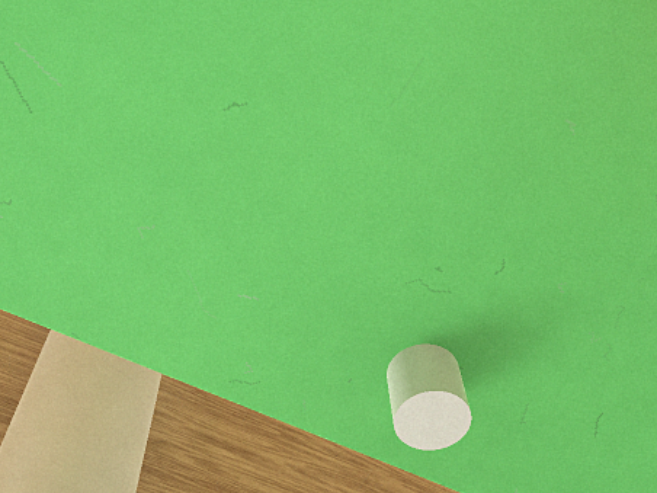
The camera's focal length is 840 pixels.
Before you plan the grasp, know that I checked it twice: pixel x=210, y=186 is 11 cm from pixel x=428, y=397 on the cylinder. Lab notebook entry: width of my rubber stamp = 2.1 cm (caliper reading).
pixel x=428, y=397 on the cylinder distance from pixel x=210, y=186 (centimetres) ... 11
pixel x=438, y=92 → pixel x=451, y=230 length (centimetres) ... 5.3
